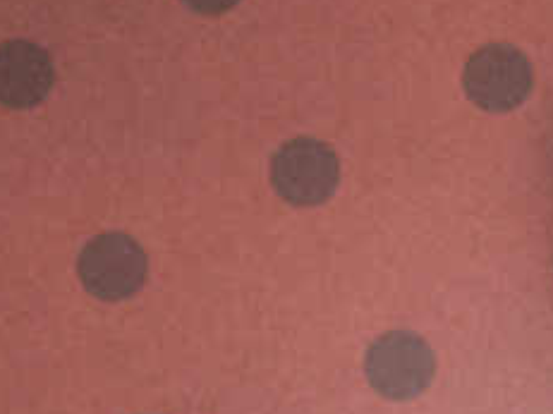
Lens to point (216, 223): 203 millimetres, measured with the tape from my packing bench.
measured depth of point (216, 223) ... 203 millimetres
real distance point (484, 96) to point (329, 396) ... 74 millimetres
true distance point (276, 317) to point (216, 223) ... 24 millimetres
